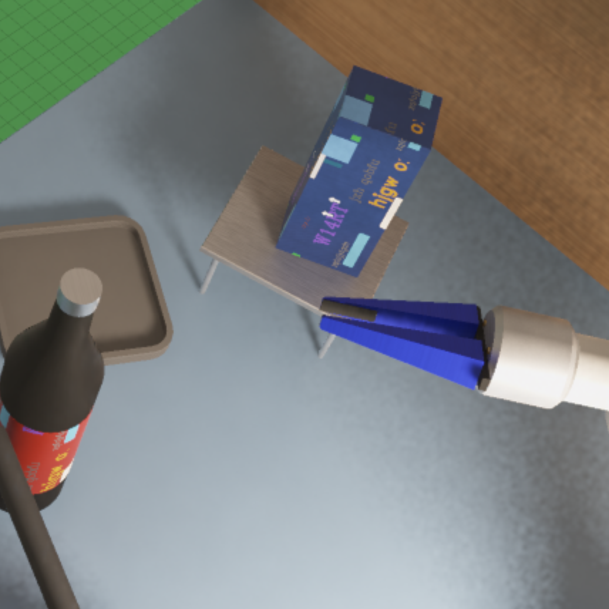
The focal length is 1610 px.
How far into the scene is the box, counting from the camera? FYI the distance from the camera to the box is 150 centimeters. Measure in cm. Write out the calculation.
Distance from the camera: about 150.0 cm (as stated)
There's nothing to calculate: the depth is 150.0 cm.
